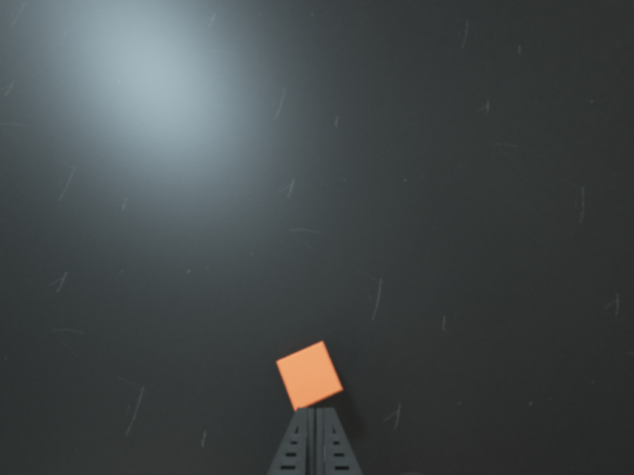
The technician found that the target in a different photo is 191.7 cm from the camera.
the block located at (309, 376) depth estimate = 23.2 cm
